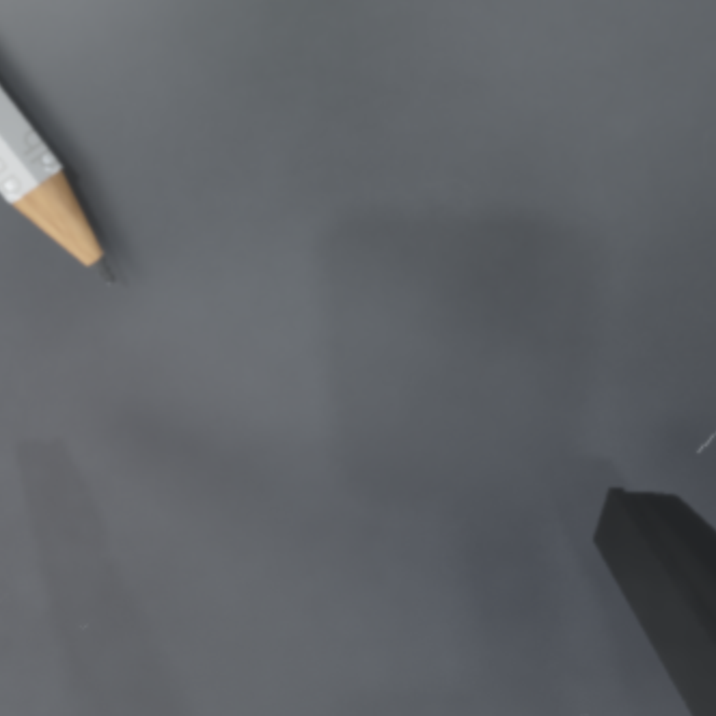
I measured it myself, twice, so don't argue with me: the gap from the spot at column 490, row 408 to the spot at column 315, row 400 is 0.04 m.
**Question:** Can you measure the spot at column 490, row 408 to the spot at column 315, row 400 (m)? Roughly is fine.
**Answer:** 0.04 m

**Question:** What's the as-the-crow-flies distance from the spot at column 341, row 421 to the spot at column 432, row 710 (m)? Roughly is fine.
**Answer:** About 0.11 m

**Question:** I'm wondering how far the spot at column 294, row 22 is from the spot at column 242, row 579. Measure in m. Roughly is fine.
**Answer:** About 0.14 m

